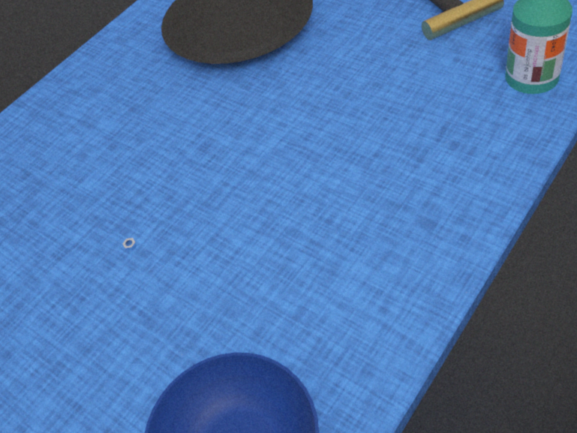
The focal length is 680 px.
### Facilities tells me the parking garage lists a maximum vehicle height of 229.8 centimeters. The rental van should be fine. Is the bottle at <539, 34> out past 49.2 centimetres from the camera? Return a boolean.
True

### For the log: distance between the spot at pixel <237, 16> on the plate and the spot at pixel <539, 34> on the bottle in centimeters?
43.9 centimetres.

